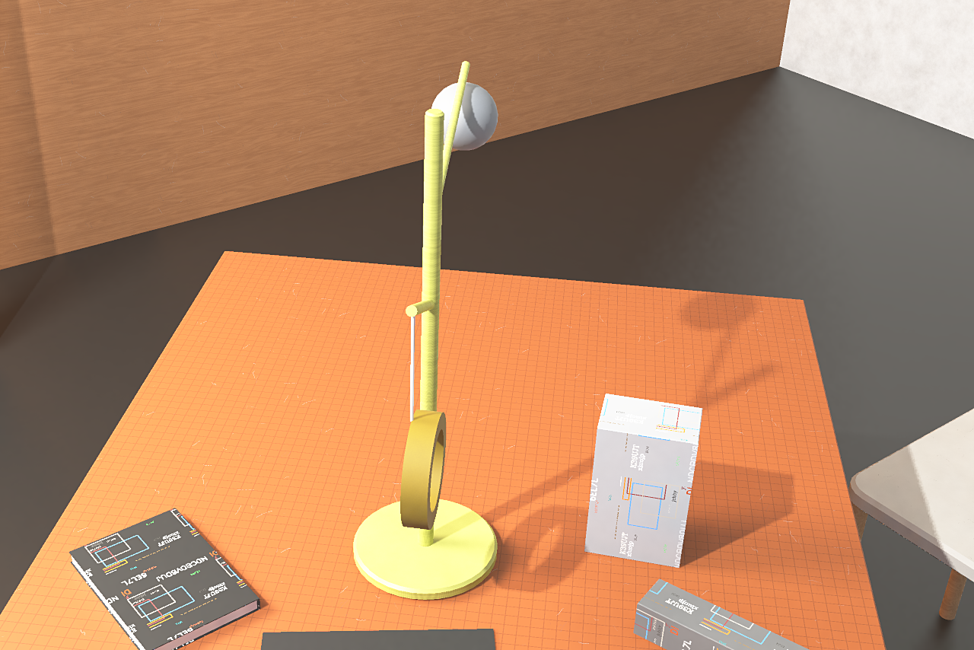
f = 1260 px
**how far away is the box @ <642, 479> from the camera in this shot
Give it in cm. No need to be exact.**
~127 centimetres

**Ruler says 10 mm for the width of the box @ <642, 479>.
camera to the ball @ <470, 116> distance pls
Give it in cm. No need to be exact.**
~121 centimetres

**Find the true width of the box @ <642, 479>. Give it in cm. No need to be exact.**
That 10 mm doesn't fit this picture. I'd estimate 10 centimetres.

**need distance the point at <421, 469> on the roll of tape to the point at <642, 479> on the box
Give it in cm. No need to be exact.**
~27 centimetres

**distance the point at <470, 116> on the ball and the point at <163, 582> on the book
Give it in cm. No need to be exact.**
~55 centimetres

